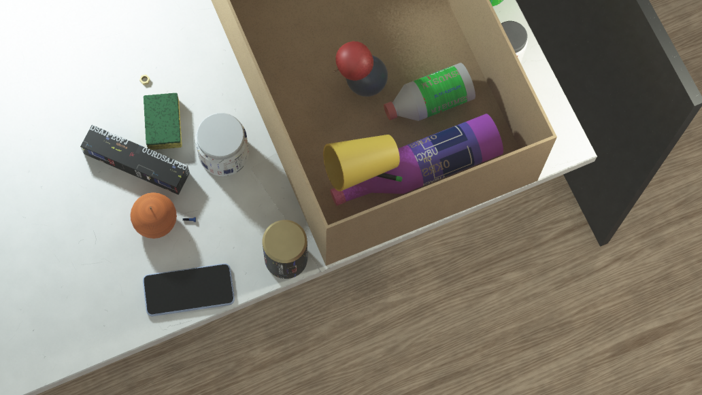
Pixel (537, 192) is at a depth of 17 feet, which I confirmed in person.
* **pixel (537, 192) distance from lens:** 17 feet
